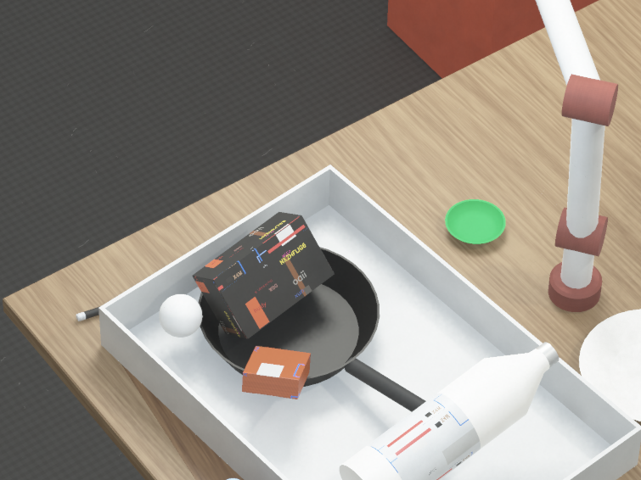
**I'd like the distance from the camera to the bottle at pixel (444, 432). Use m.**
3.67 metres

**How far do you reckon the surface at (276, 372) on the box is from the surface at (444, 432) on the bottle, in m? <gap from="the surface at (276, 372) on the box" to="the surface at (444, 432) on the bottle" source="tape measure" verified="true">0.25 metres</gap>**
0.25 metres

